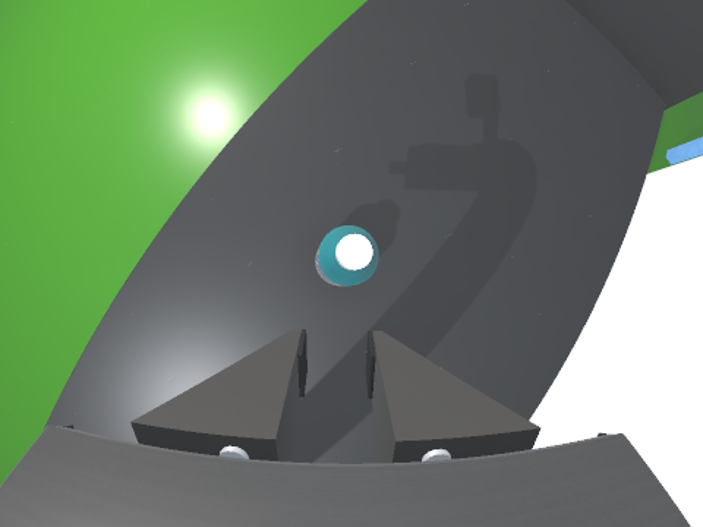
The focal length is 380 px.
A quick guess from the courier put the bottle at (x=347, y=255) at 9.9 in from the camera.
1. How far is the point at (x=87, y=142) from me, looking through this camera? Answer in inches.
approx. 49.1 in
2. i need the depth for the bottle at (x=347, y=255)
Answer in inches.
approx. 12.4 in
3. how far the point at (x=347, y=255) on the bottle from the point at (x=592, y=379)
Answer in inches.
approx. 22.6 in
